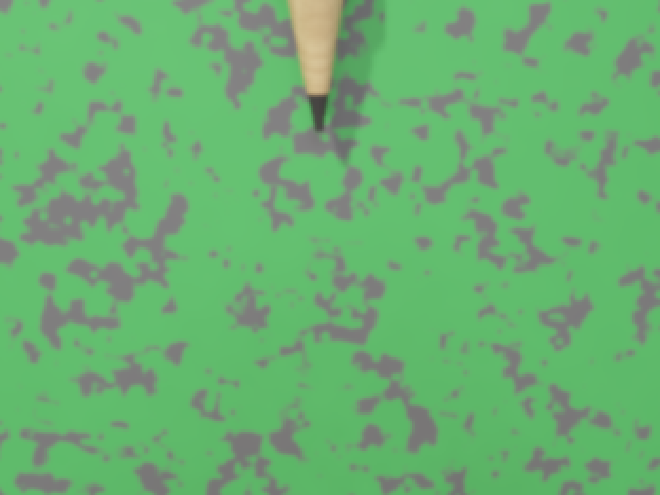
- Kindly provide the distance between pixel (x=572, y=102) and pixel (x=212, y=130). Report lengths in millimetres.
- Approximately 97 millimeters.
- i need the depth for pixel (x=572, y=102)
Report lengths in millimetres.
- Approximately 240 millimeters.
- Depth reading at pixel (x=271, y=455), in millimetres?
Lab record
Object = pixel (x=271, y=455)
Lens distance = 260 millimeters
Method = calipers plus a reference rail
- 260 millimeters.
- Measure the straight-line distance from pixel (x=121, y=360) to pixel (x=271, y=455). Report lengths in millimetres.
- Approximately 51 millimeters.
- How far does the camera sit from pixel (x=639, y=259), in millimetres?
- Approximately 251 millimeters.
